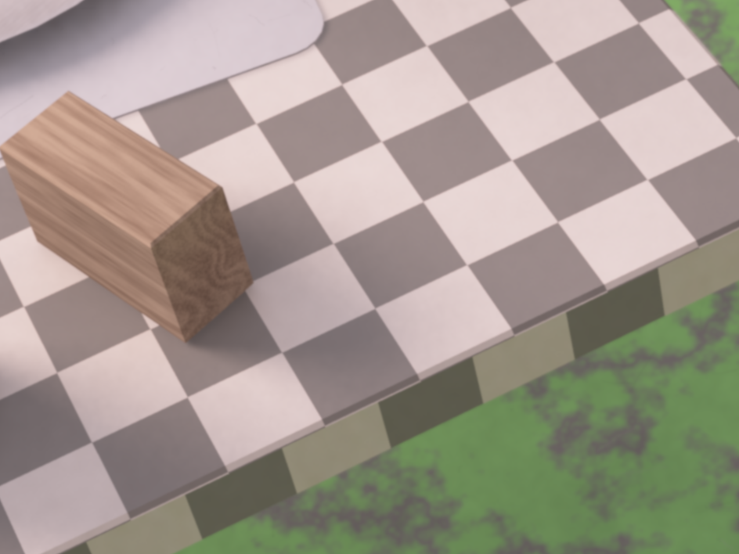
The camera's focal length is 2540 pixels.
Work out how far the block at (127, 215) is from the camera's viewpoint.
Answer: 82.4 centimetres
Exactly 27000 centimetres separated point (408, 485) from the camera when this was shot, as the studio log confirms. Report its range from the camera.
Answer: About 162.2 centimetres, going by the photo. Is 27000 centimetres a typo?
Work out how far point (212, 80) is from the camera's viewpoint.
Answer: 93.1 centimetres
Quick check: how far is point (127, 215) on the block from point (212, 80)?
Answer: 12.1 centimetres
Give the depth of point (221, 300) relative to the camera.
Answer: 85.4 centimetres
